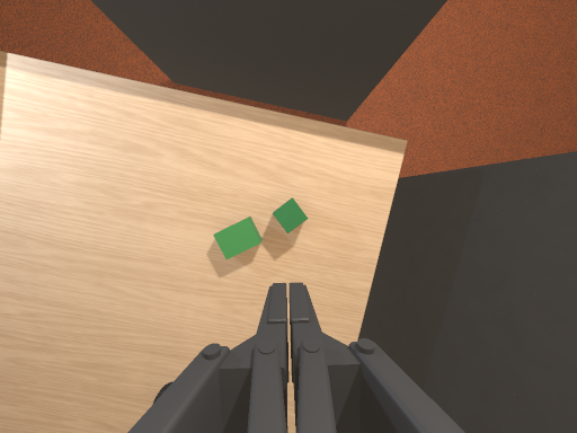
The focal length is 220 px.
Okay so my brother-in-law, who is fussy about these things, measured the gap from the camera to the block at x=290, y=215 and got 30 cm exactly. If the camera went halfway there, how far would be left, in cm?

15 cm

